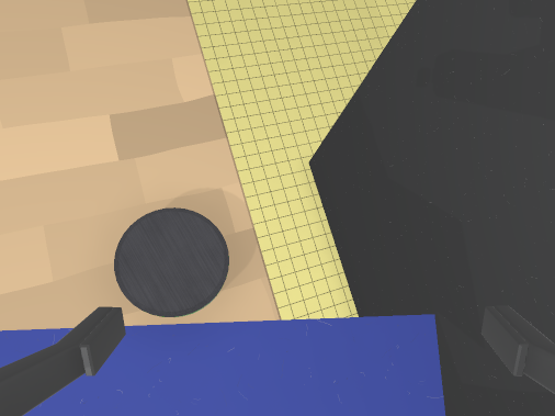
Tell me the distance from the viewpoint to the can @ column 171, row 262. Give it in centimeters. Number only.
29.8
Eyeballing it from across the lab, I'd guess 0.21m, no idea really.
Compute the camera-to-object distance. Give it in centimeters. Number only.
29.8
